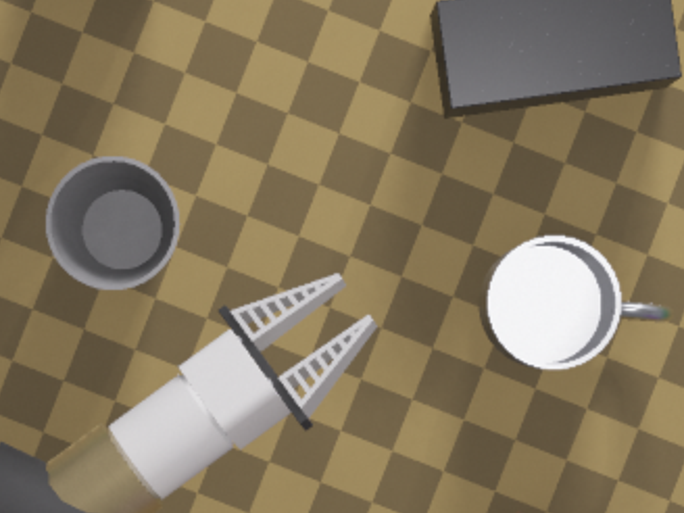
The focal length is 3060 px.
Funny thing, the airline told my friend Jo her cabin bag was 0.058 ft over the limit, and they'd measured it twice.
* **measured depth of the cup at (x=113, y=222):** 6.4 ft
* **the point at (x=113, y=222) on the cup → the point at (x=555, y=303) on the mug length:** 0.9 ft
